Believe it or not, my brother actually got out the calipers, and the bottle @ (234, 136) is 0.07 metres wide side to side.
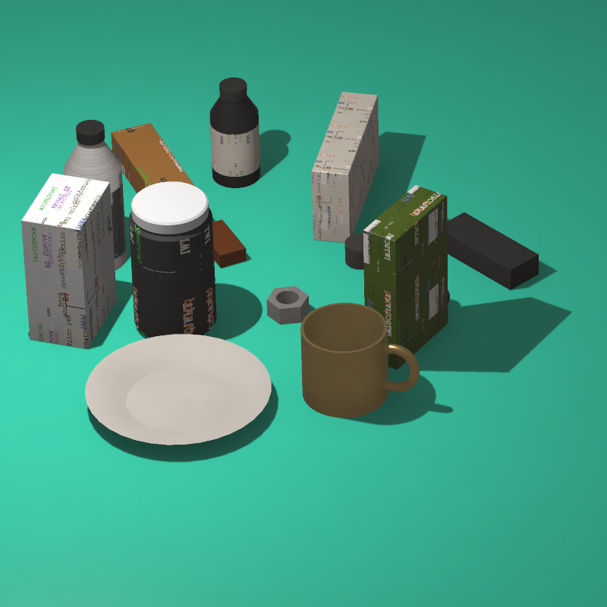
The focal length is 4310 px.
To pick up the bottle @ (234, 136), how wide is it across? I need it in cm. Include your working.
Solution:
Real span ≈ 7.0 cm (from the question)
Answer: 7.0 cm
